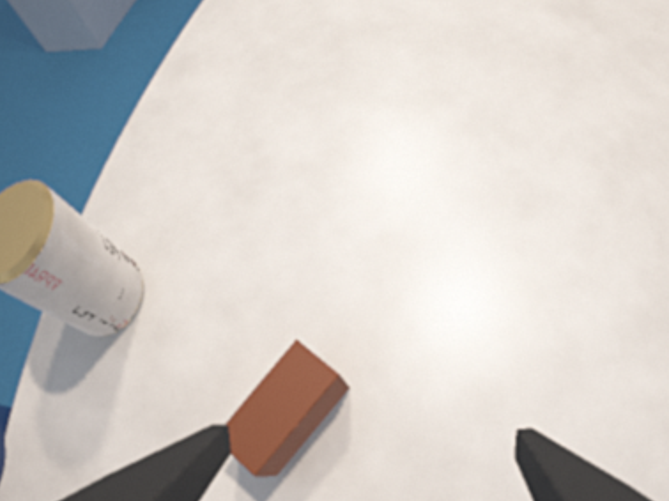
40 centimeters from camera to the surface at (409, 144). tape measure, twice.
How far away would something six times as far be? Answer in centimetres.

240

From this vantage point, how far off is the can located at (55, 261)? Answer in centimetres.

27.9

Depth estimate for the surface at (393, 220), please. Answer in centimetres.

37.4

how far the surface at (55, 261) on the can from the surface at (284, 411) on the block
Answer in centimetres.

16.3

